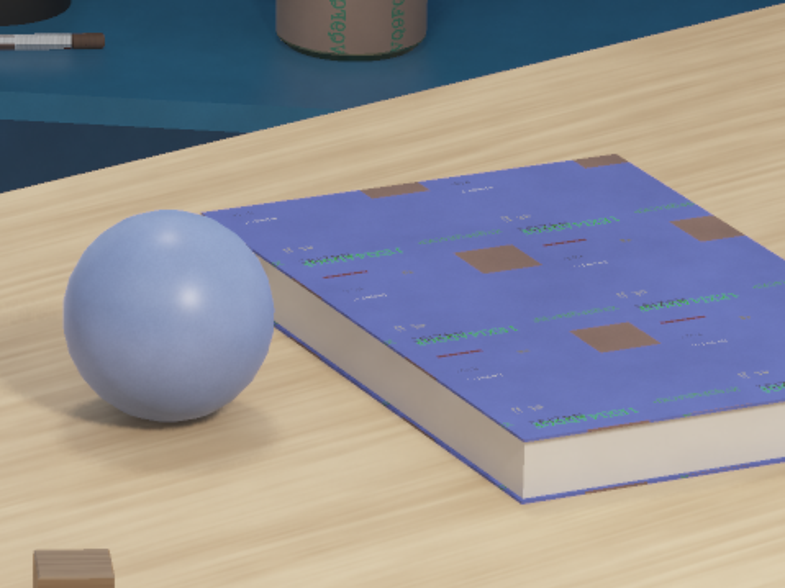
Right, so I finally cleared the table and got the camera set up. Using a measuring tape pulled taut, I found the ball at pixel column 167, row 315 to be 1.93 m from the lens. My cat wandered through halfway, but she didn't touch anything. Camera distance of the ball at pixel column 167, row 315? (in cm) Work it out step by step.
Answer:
Distance ≈ 193.0 cm (from the question)
Answer: 193.0 cm
